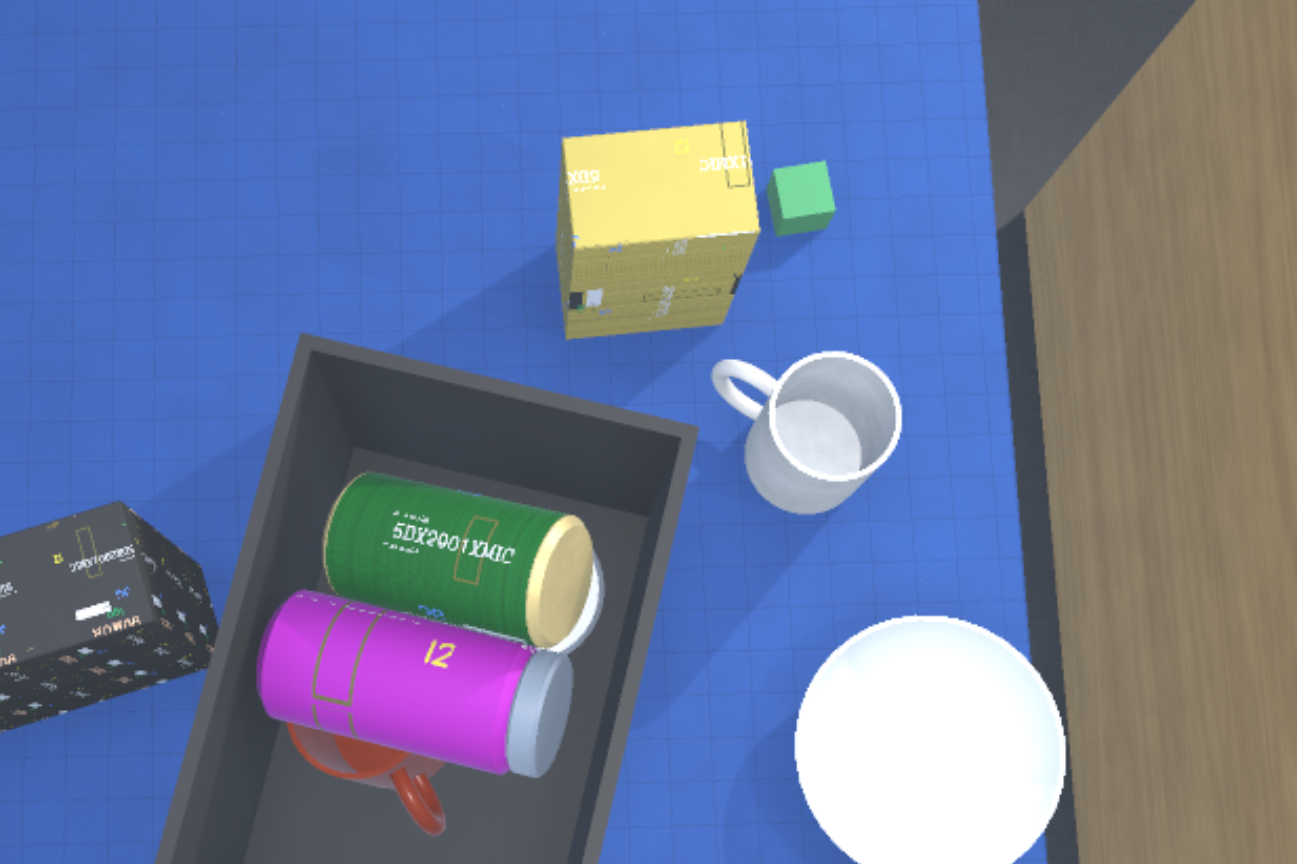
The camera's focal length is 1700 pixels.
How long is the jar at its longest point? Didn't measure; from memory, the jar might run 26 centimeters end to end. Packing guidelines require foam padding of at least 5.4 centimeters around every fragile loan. around 15 centimeters
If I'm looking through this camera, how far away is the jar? around 82 centimeters
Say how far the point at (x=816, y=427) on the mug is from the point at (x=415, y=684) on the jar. around 35 centimeters
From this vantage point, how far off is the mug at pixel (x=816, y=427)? around 104 centimeters
